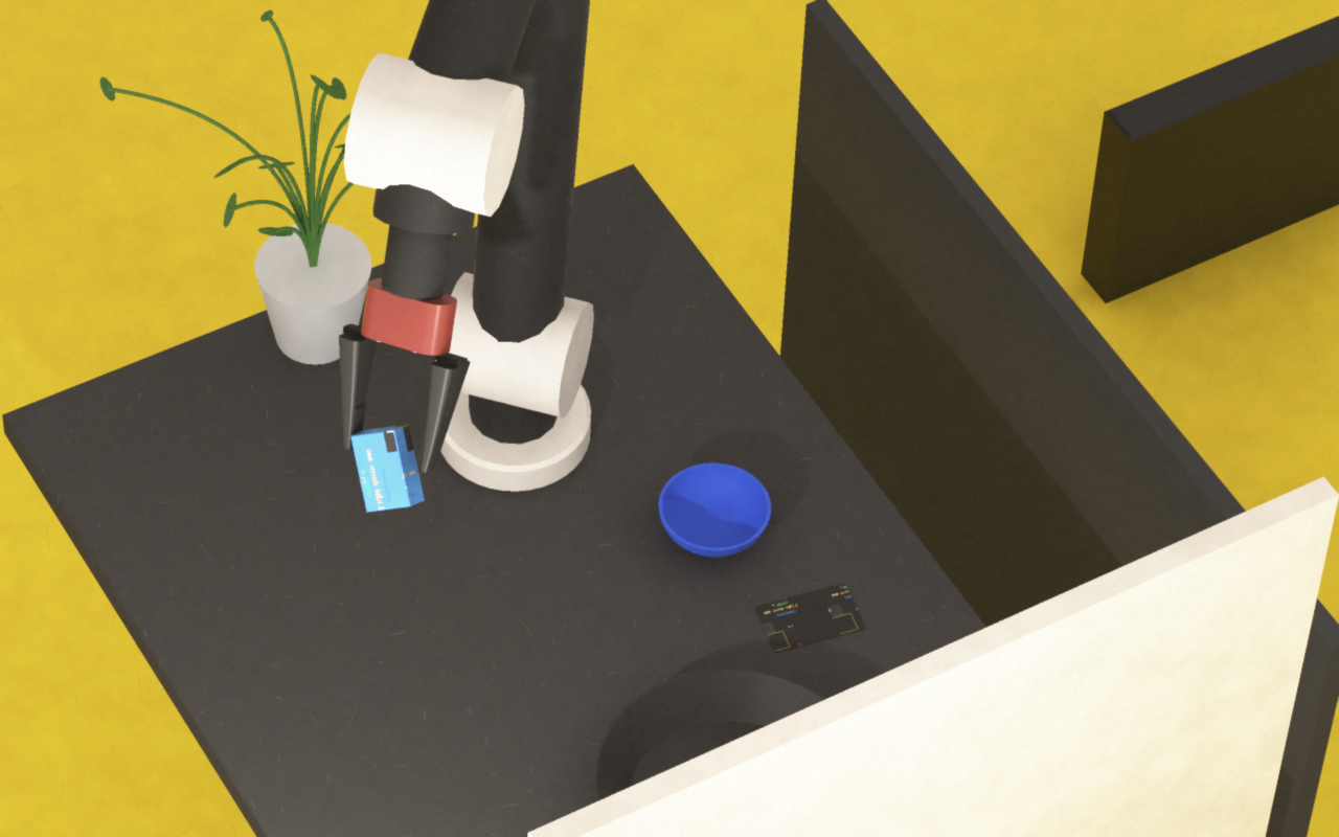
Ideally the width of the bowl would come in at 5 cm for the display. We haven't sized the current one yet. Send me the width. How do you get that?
Distance ~ 434.8 cm
Opposite edges: (659, 510), (770, 510)
Size in pixels = 770 - 659 = 111 px
Focal length ~ 4870 px
Actual size = distance * size in pixels / focal length = 434.8 * 111 / 4870 = 9.9 cm
